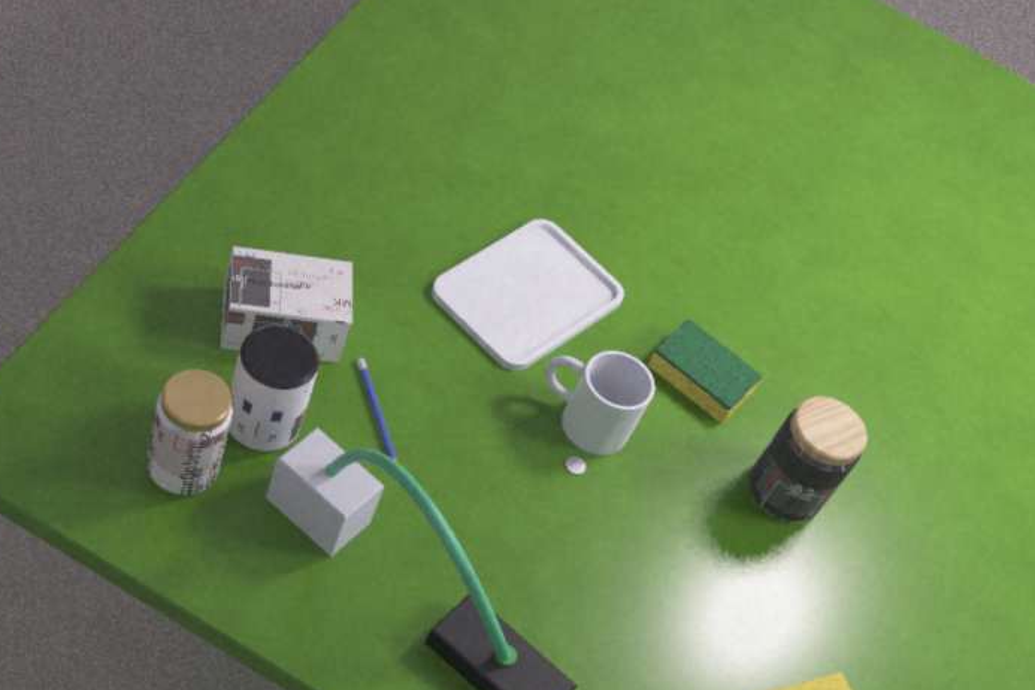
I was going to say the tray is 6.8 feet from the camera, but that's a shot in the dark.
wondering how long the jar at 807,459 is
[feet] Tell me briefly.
The longest visible dimension of the jar at 807,459 is 0.4 feet.
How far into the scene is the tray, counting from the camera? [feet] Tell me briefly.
The camera is separated from the tray by 5.9 feet.
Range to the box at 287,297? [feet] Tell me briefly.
Seen from the camera, the box at 287,297 lies at a depth of 5.4 feet.
